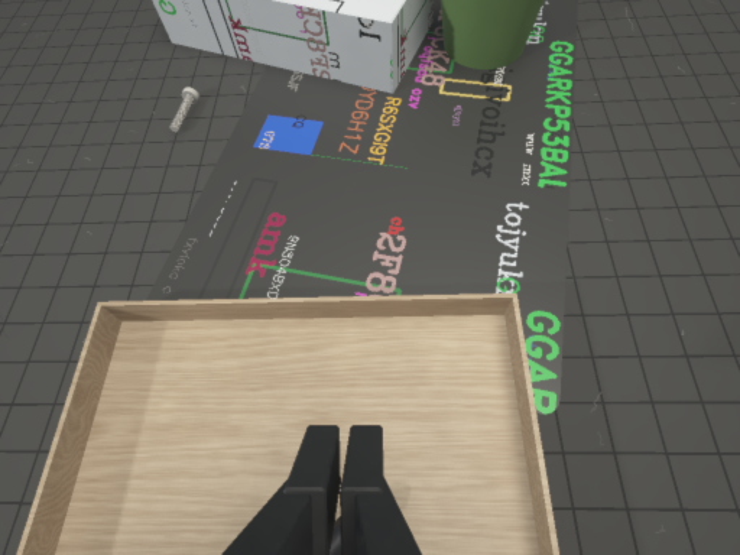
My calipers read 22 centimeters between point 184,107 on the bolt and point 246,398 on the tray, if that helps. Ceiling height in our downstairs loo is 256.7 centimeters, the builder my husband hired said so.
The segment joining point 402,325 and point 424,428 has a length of 5.3 centimeters.
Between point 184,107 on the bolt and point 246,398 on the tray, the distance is 22 centimeters.
